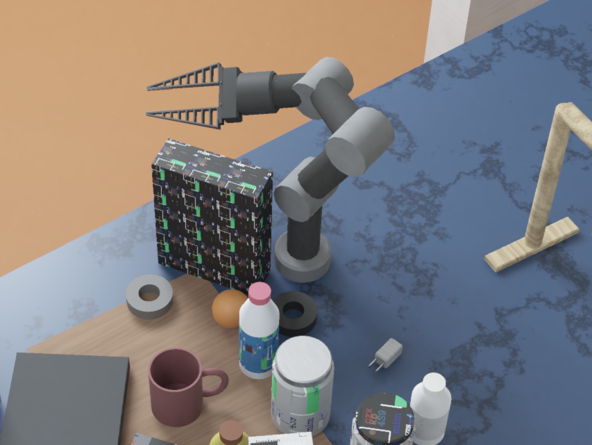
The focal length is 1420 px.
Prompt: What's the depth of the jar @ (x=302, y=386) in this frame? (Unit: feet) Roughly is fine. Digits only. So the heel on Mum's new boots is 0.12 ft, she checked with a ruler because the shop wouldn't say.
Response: 6

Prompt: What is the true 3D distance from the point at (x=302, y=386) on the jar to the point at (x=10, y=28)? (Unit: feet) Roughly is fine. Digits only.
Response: 7

